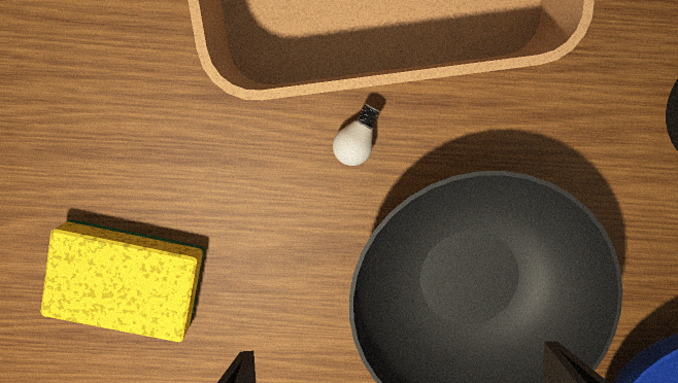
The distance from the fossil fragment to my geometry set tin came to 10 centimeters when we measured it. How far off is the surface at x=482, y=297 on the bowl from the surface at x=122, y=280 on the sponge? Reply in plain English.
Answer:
Just about 26.8 centimeters.
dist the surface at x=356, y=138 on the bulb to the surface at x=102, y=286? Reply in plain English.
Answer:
Somewhere around 20.9 centimeters.
